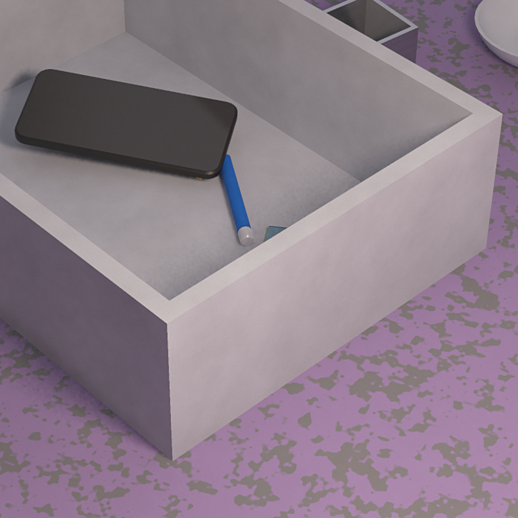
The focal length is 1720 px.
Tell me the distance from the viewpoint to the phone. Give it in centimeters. 131cm
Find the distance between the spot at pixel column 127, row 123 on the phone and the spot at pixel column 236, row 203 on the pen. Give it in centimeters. 11cm
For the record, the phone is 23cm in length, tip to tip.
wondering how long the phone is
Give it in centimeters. 23cm
